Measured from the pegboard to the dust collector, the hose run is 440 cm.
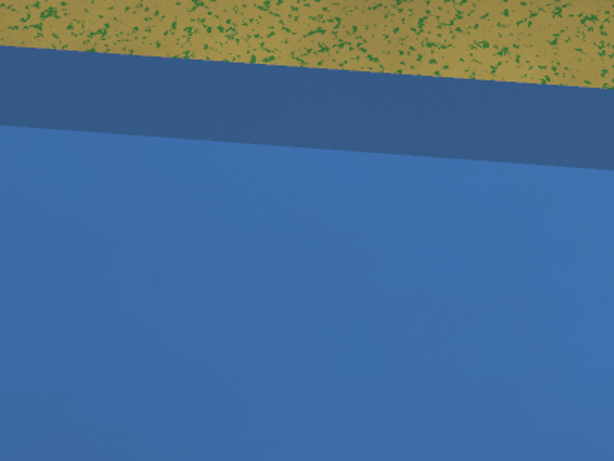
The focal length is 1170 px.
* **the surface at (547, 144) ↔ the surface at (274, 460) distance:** 11 cm
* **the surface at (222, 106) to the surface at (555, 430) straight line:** 10 cm
